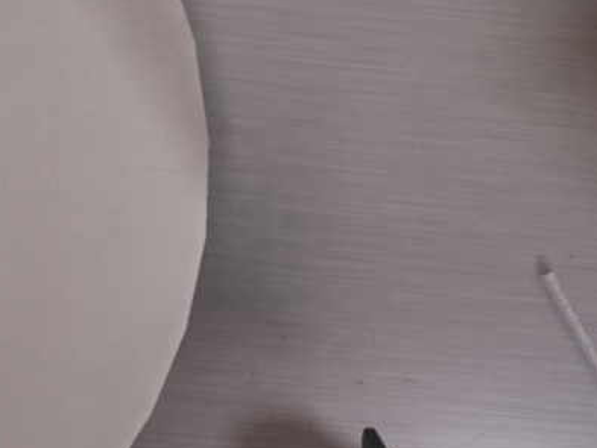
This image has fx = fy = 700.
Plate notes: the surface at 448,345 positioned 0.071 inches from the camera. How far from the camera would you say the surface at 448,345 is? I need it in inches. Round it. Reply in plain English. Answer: It looks closer to 8 inches, so I'd double-check that 0.071 inches.
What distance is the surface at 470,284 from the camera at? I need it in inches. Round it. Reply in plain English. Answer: Around 8 inches.
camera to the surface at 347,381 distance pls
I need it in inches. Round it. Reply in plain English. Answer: I'd estimate 8 inches.
